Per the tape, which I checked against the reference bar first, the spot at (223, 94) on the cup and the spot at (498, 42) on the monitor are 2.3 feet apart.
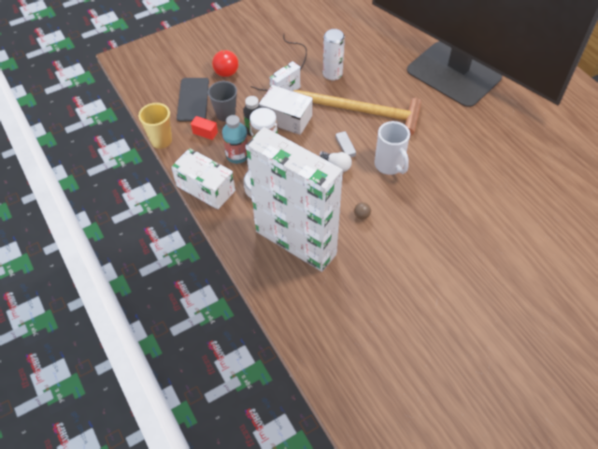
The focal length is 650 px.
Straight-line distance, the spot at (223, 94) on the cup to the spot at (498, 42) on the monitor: 2.3 feet.
